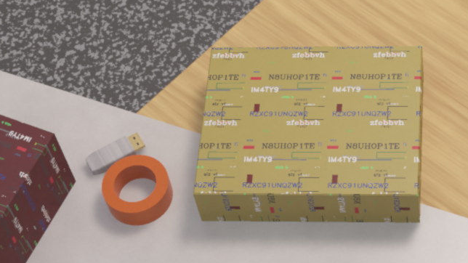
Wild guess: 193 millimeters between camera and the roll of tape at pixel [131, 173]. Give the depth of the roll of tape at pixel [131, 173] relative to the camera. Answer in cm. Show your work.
Real span ≈ 4.9 cm
Endpoints: (107, 203), (168, 176)
Span in the image = √((168 − 107)² + (203 − 176)²) = 67 px
Focal length ≈ 1410 px
Distance from the camera = focal length × real span ÷ span in the image = 1410 × 4.9 ÷ 67 = 103.1 cm
